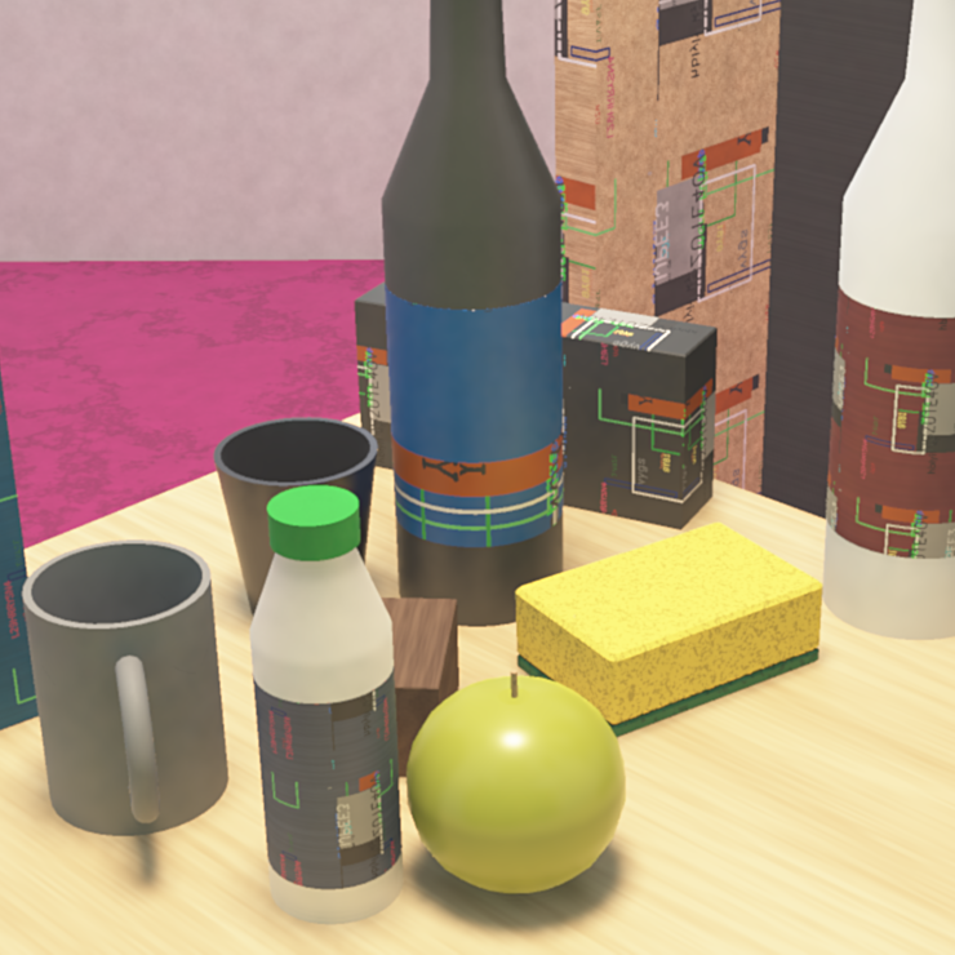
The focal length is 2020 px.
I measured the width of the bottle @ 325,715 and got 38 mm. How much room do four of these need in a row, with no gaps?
152 mm

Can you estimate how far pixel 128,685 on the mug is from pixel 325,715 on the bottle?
66 mm

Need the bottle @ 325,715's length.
127 mm

